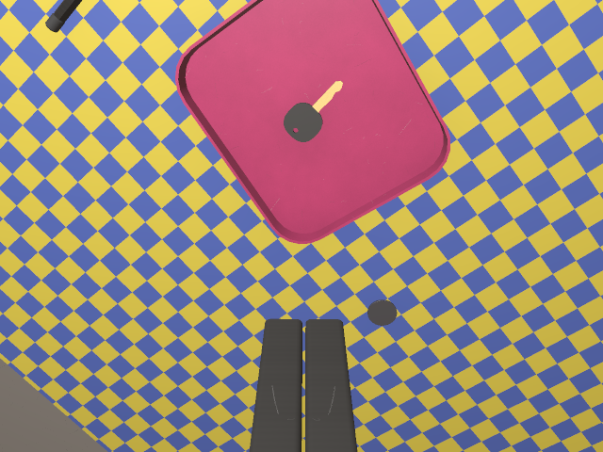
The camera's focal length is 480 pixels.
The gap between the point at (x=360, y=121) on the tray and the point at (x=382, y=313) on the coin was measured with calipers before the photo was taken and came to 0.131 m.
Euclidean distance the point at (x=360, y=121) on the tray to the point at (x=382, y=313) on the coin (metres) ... 0.131
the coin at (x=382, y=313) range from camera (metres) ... 0.331
